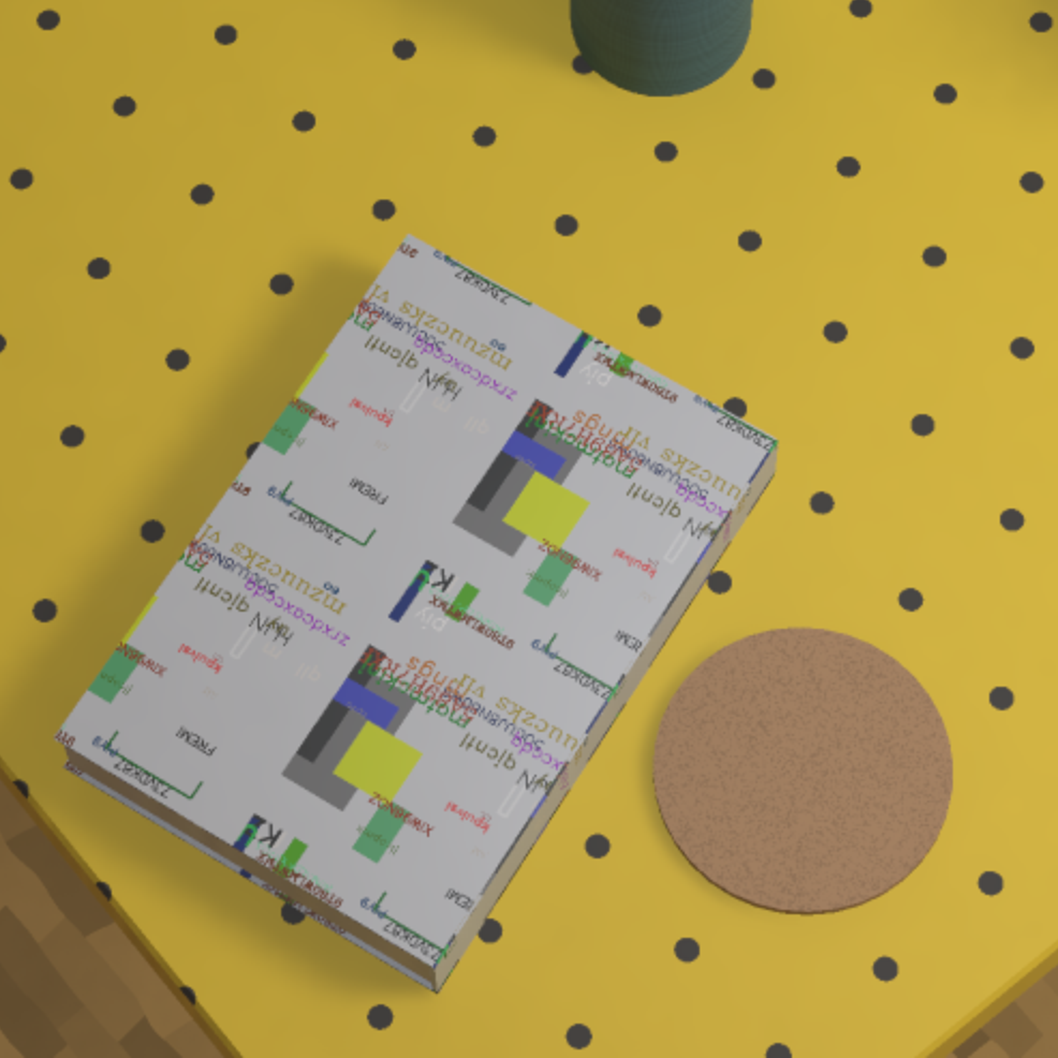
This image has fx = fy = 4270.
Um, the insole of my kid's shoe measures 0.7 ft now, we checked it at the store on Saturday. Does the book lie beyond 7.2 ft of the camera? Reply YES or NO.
NO
